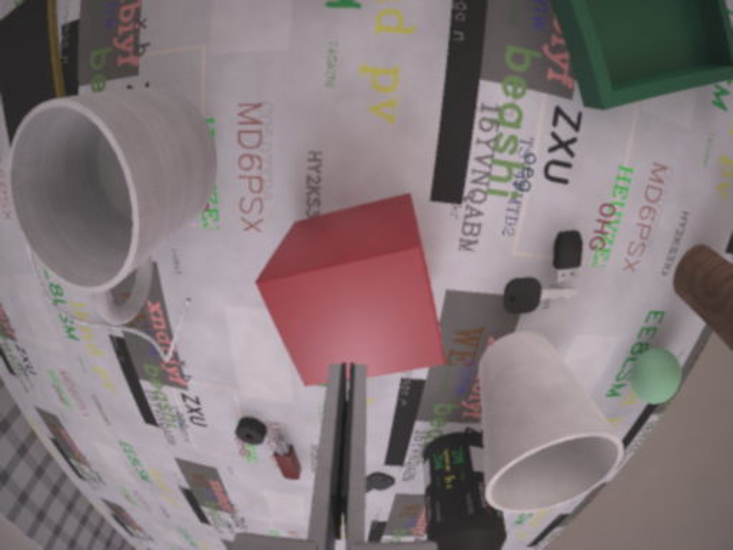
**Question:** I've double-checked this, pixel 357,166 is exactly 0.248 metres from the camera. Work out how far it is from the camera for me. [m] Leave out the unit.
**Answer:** 0.248

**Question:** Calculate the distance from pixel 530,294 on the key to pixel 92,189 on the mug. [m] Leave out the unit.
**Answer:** 0.368

